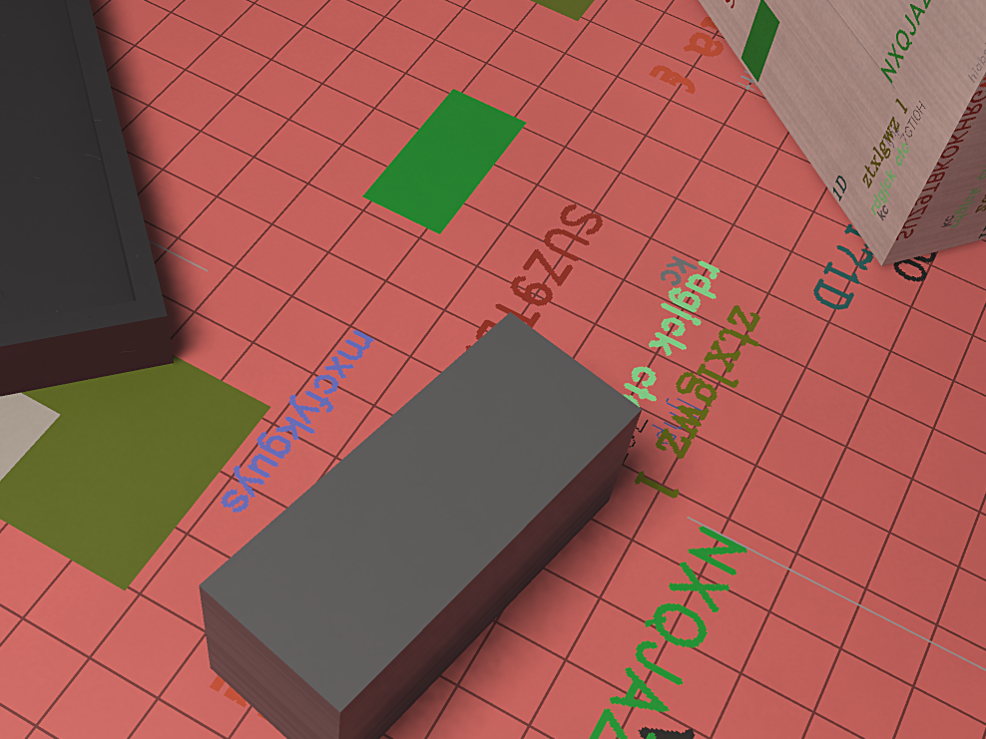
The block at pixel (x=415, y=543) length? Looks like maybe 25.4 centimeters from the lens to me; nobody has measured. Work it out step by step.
Depth ≈ 19.6 cm
Opposite edges: (249, 704), (578, 362)
Size in pixels = √((578 − 249)² + (704 − 362)²) = 475 px
Focal length ≈ 1380 px
True size = depth × size in pixels ÷ focal length = 19.6 × 475 ÷ 1380 = 6.7 cm
